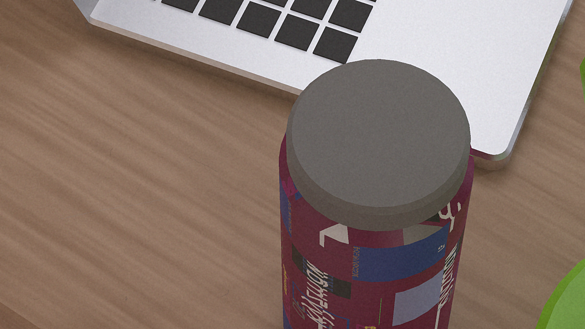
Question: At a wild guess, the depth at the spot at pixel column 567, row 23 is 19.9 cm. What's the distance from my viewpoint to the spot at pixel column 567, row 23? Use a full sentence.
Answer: The spot at pixel column 567, row 23 is at a depth of 77 cm.

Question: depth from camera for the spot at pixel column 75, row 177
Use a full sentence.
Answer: The depth of the spot at pixel column 75, row 177 is 72.9 cm.

